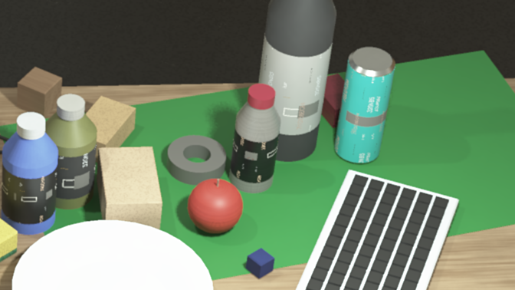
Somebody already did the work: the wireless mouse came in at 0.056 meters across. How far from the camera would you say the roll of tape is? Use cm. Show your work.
Real size ~ 6.6 cm
Endpoints: (167, 157), (225, 163)
Size in the image = sqrt((225 - 167)**2 + (163 - 157)**2) = 58 px
Focal length ~ 2020 px
Distance from the camera = focal length * real size / size in the image = 2020 * 6.6 / 58 = 229.9 cm
